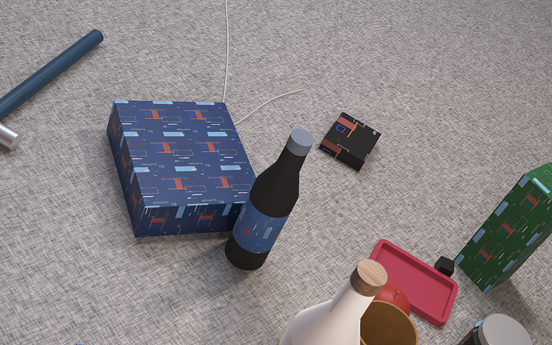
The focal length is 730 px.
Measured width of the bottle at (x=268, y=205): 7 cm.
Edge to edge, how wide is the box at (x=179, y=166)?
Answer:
23 cm
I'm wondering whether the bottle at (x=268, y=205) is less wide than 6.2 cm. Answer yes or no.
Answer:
No
